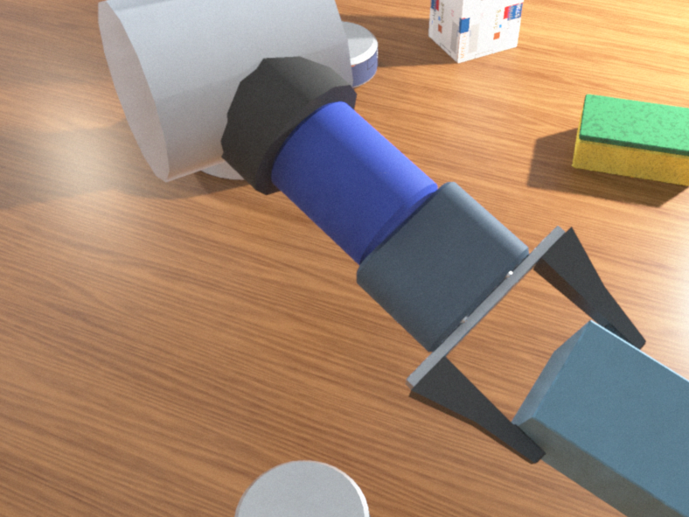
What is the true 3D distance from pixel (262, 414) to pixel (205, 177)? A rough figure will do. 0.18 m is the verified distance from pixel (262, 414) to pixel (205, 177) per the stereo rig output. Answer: 0.18 m.
